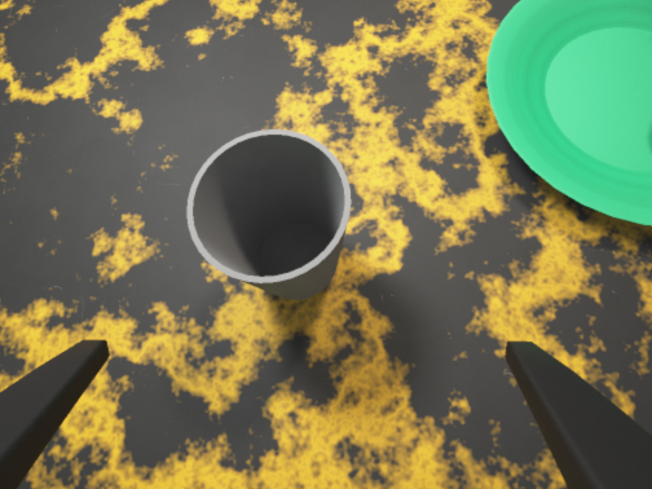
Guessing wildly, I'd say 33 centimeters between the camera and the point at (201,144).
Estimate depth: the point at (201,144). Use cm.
36.5 centimeters.

